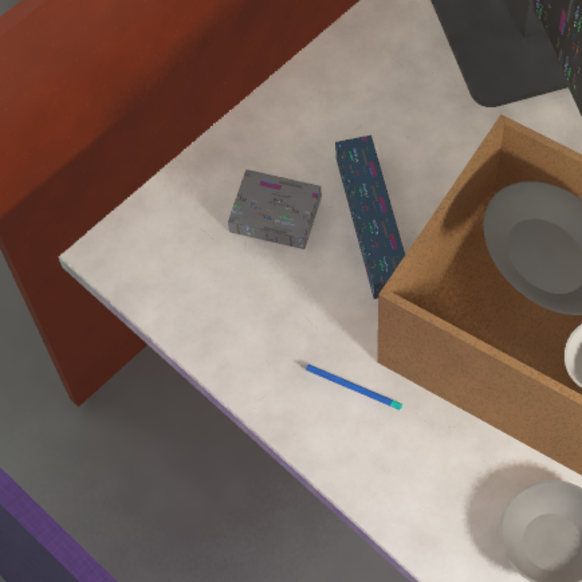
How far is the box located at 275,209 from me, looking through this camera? 1.71 meters
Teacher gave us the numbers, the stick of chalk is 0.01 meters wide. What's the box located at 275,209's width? 0.1 meters
